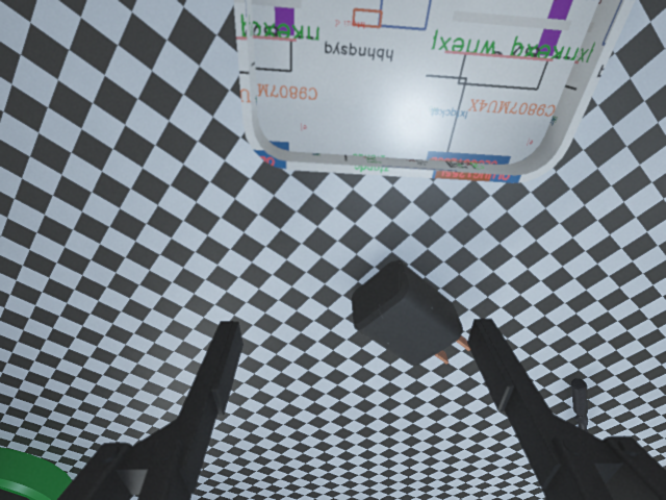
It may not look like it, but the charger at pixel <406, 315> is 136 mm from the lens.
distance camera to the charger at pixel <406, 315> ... 136 mm
